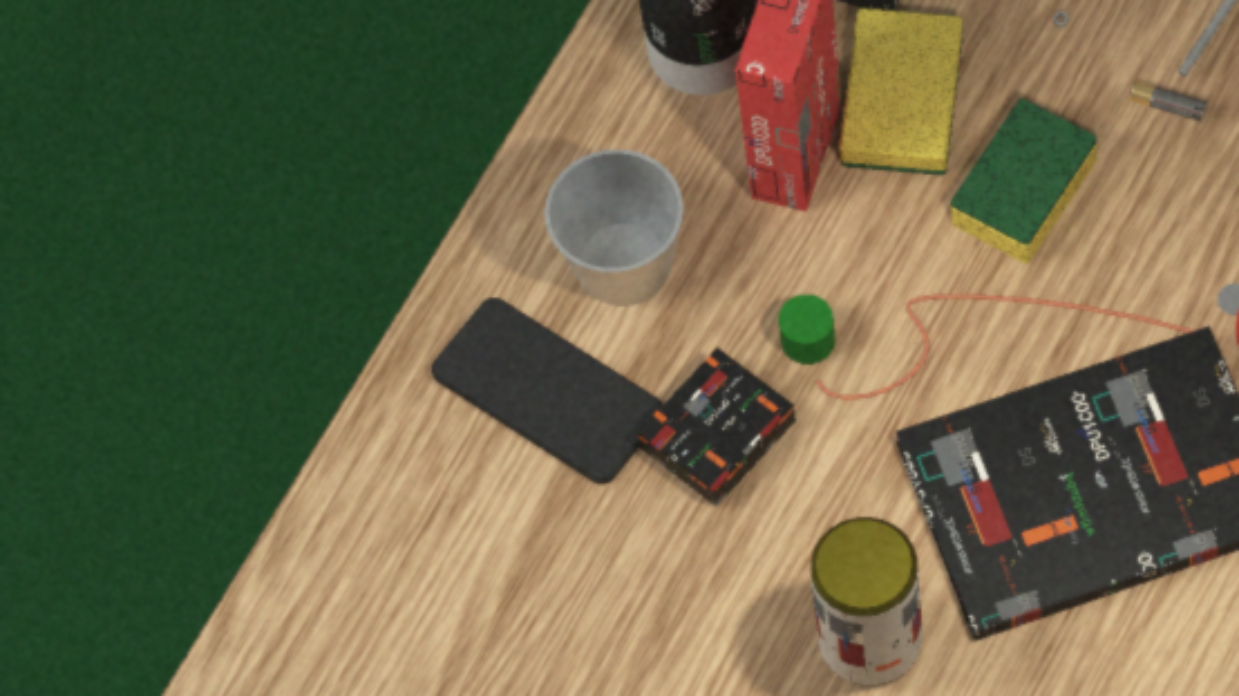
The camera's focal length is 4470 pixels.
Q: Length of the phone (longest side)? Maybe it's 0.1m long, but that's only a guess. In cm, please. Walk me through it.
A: Distance ≈ 290.0 cm
Endpoints: (459, 334), (636, 447)
Apparent size = sqrt((636 - 459)^2 + (447 - 334)^2) = 210 px
Physical size = distance * apparent size / focal length = 290.0 * 210 / 4470 = 13.6 cm
